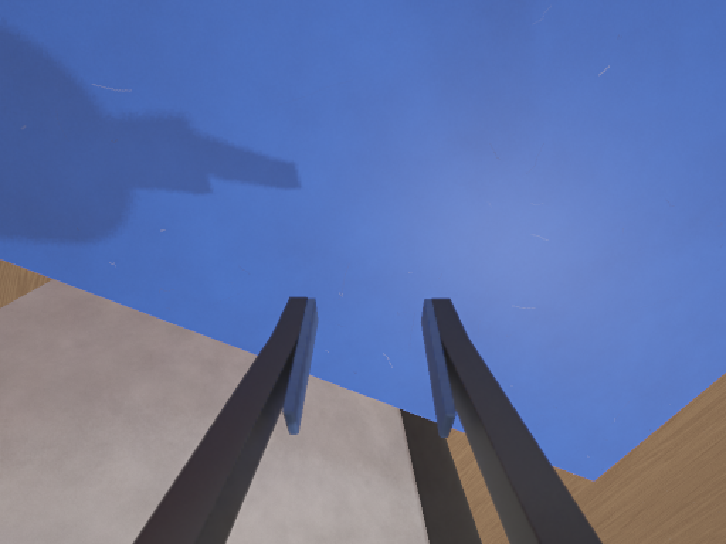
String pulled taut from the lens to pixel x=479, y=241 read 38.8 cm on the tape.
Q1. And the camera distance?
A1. That's 38.8 cm.

